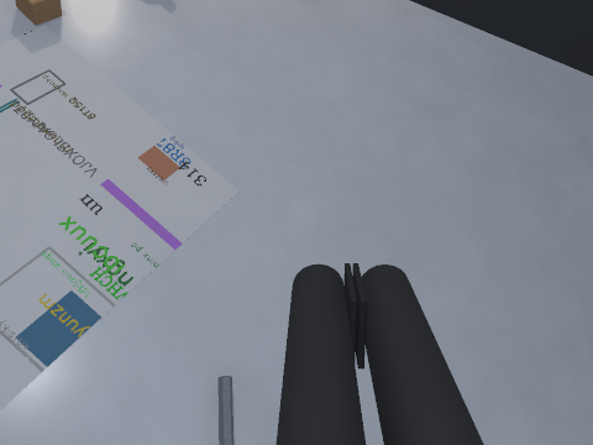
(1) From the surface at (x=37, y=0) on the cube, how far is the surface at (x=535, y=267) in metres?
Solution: 0.477 m
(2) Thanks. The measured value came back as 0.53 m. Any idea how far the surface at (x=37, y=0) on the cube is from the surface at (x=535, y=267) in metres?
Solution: 0.53 m
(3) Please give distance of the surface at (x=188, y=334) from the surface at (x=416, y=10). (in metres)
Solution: 0.518 m
